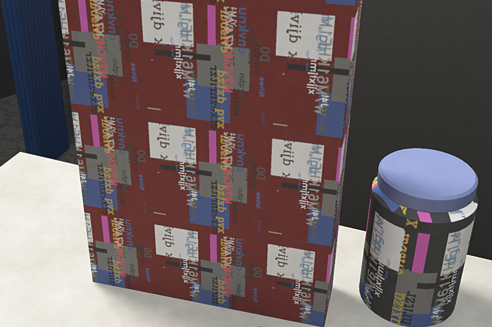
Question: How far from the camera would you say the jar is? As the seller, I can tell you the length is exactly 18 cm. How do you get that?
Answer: Real size = 18.0 cm (given)
Endpoints: (396, 323), (434, 150)
Size in pixels = √((434 - 396)² + (323 - 150)²) = 177 px
Focal length ≈ 680 px
Depth = focal length · real size / size in pixels = 680 · 18.0 / 177 = 69.2 cm
